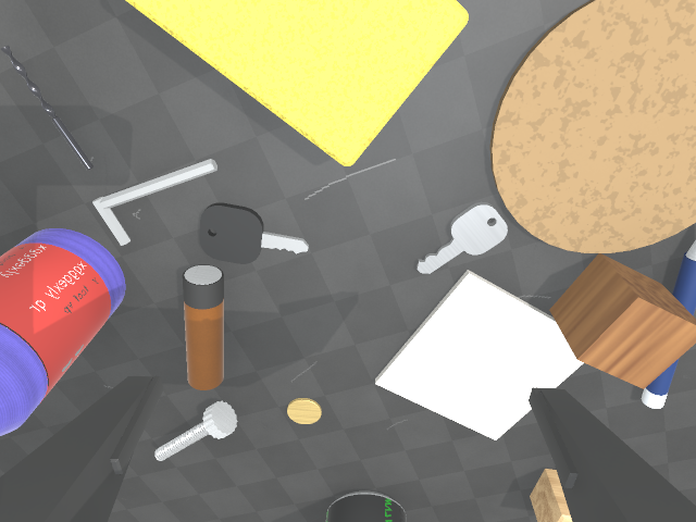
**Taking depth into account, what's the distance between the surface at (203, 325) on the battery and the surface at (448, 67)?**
153 mm

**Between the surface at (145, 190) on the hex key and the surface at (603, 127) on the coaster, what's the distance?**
187 mm

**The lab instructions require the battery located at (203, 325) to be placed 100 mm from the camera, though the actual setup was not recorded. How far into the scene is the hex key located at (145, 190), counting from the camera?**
201 mm

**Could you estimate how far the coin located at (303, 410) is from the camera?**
266 mm

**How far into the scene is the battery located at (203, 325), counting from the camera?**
219 mm

